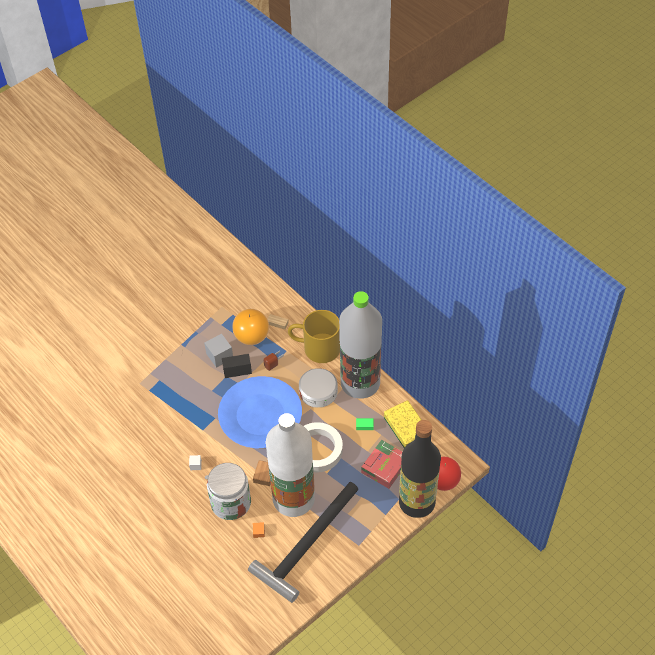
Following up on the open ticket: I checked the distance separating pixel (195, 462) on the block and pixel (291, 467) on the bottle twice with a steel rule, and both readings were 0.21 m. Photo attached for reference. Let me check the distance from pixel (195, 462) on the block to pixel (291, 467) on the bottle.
0.21 m
